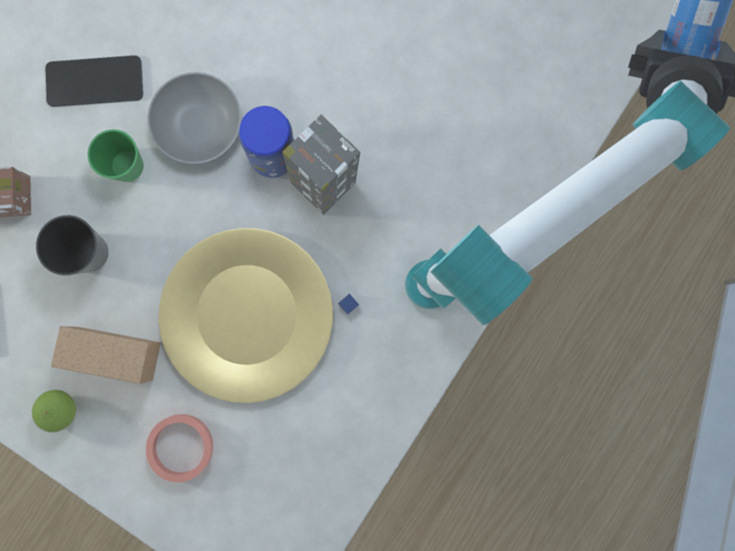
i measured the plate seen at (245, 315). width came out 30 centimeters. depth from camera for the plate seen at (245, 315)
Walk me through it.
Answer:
Physical size = 30.0 cm (from the question)
Endpoints: (159, 315), (332, 315)
Size in pixels = 332 - 159 = 173 px
Focal length ≈ 780 px
Distance from the camera = focal length * physical size / size in pixels = 780 * 30.0 / 173 = 135.3 cm
